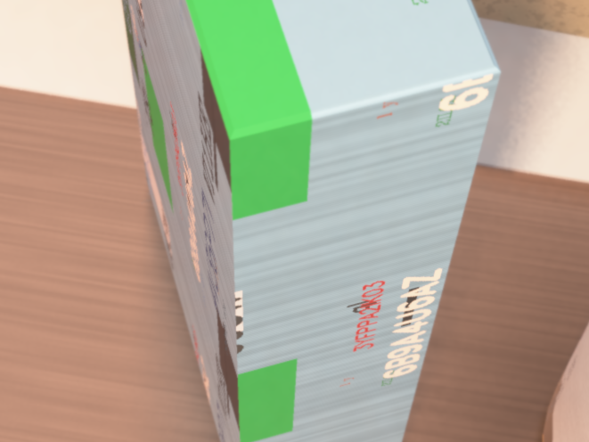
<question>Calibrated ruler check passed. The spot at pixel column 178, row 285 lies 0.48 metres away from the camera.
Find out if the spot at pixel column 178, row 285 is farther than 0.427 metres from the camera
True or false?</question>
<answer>True</answer>
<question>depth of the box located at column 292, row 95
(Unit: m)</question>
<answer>0.251 metres.</answer>
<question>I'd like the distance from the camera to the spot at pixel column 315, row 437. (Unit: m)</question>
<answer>Depth: 0.409 metres.</answer>
